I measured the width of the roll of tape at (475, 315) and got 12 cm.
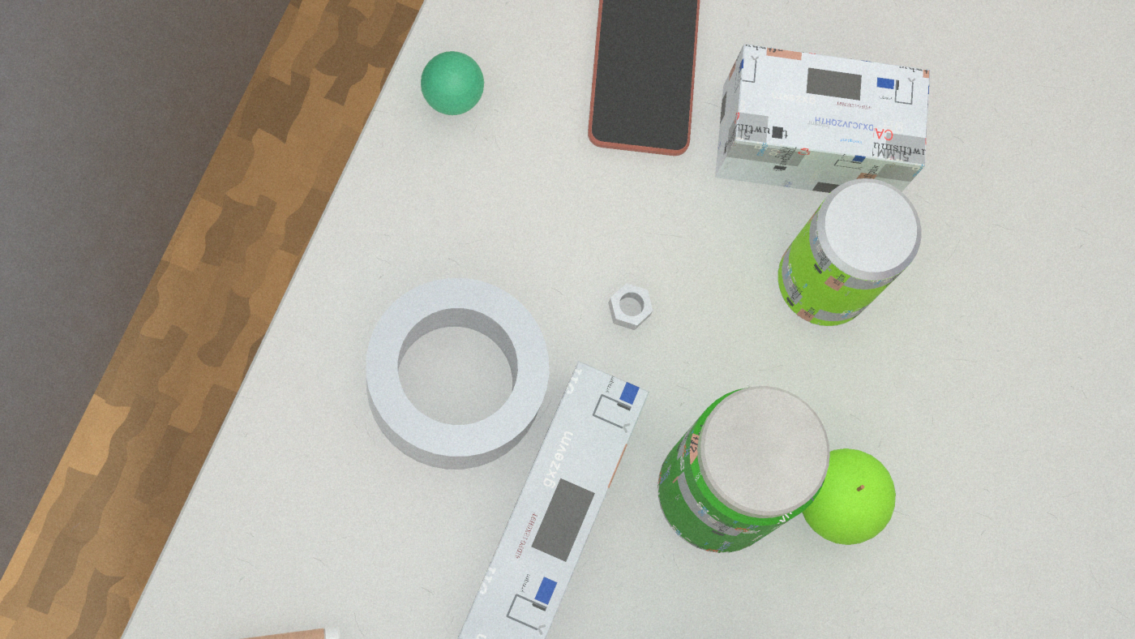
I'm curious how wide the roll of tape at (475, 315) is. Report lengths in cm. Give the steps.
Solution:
True span = 12.0 cm (your figure)
Answer: 12.0 cm
